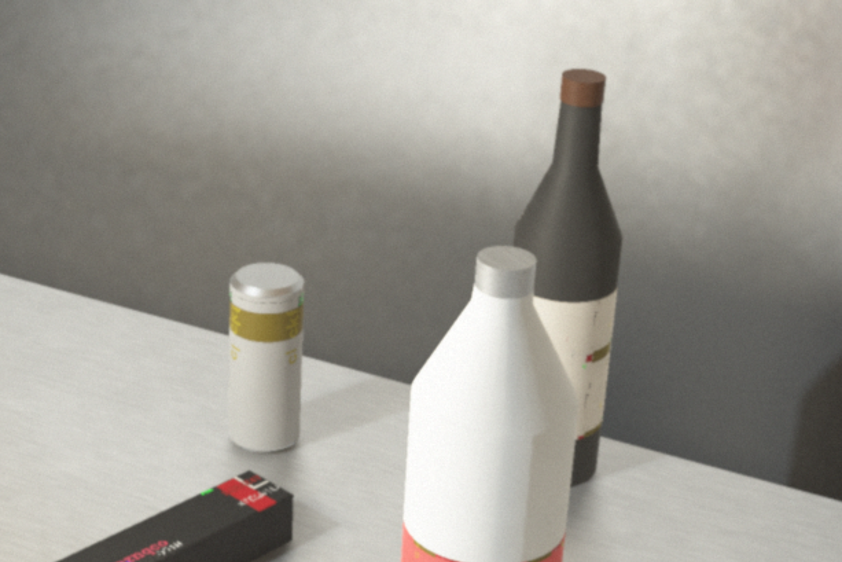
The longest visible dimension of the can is 140mm.
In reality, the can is 52mm wide.
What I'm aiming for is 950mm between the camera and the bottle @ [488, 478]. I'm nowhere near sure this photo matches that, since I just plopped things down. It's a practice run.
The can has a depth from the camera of 1305mm.
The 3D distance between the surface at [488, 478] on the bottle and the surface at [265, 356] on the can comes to 409mm.
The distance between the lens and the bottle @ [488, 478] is 926mm.
